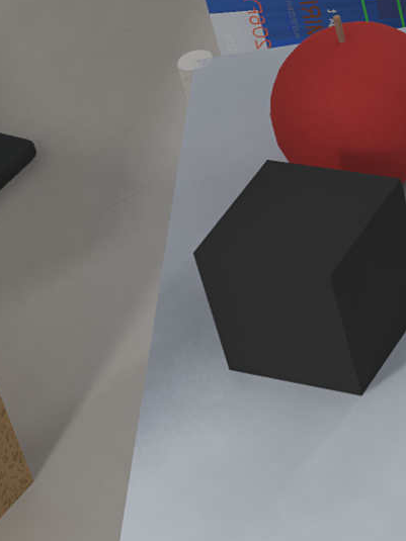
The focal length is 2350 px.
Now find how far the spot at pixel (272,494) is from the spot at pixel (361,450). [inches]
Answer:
1.3
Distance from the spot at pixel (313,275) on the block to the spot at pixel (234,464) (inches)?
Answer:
2.7
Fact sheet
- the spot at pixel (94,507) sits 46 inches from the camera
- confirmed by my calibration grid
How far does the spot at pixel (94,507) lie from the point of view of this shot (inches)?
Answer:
46
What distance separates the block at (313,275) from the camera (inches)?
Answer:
30.3
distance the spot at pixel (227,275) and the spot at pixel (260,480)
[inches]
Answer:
2.8
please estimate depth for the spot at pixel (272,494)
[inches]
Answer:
30.3
